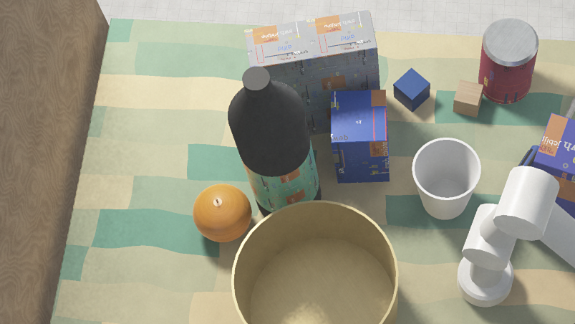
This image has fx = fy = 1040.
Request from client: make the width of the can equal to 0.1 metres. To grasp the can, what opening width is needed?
0.07 metres

